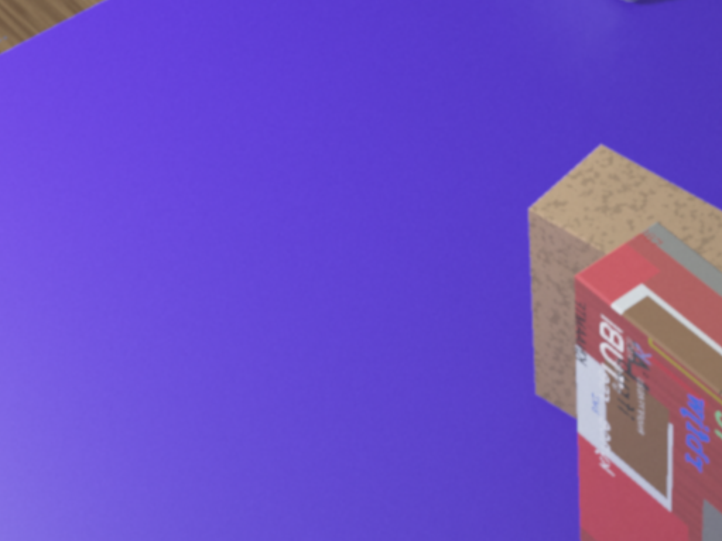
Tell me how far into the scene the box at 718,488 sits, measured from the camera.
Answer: Somewhere near 78.6 centimetres.
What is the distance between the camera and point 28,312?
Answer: About 104.2 centimetres.
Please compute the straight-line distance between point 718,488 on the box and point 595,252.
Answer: Roughly 14.5 centimetres in a straight line.
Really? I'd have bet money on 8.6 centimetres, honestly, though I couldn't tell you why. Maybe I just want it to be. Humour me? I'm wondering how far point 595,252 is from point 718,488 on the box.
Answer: It comes to 14.5 centimetres.
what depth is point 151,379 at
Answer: Somewhere near 101.4 centimetres.
